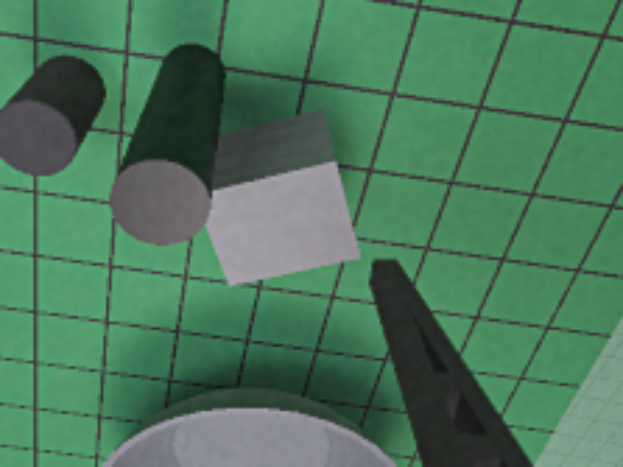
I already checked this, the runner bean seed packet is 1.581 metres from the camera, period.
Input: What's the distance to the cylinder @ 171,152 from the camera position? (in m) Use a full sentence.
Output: Along the camera's viewing axis, the cylinder @ 171,152 is 0.121 metres out.
